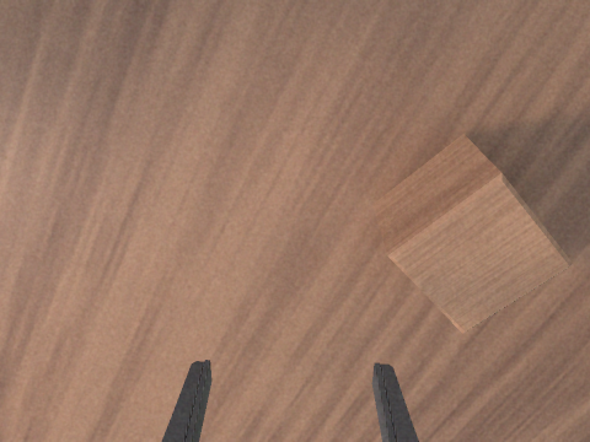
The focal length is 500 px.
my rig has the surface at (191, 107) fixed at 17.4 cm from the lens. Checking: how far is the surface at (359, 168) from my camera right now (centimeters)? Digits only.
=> 18.3
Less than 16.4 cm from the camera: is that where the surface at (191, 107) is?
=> No.
